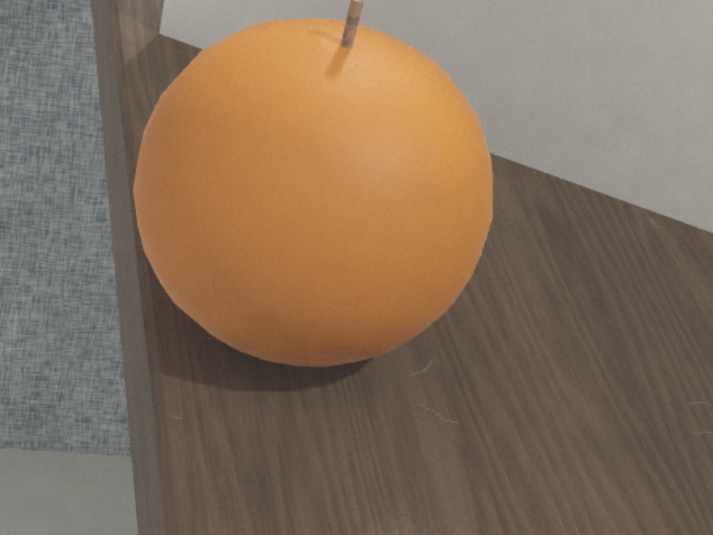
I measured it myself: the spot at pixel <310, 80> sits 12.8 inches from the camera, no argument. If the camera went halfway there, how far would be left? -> It works out to 6.4 inches.
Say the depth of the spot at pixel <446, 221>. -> The camera is 13 inches from the spot at pixel <446, 221>.
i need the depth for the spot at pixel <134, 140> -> That's 16.7 inches.
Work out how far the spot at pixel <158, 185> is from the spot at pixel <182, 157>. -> It comes to 0.4 inches.
